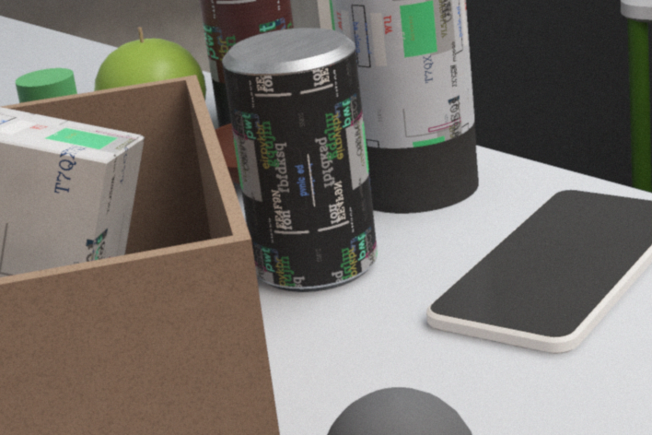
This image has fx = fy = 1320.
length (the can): 13.3 cm.
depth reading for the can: 64.1 cm.
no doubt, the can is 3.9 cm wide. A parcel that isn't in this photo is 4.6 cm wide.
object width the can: 3.9 cm.
